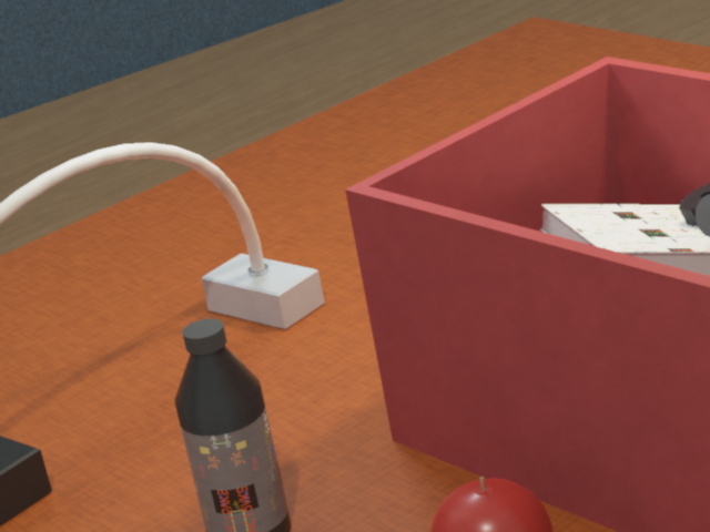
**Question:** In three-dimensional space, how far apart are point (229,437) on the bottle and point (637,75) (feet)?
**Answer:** approx. 1.5 feet

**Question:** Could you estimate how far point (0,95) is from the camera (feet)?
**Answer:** approx. 16 feet

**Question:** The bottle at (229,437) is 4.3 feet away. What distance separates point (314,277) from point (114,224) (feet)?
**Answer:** approx. 1.2 feet

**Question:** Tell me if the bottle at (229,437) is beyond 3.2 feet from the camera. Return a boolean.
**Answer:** true

